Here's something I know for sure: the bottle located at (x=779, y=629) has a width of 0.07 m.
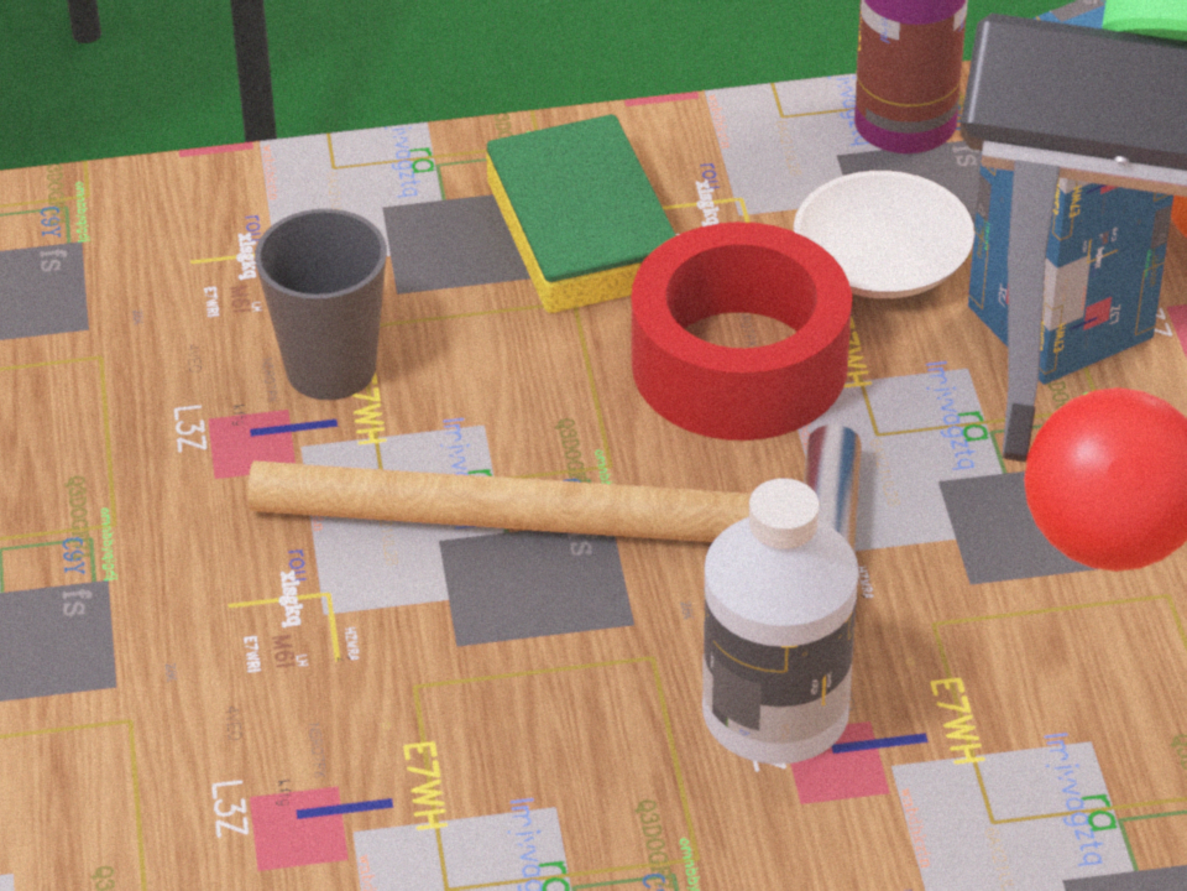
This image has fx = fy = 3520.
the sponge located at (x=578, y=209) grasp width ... 0.08 m
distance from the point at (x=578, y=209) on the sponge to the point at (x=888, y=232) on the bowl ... 0.17 m
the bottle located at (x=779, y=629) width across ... 0.07 m
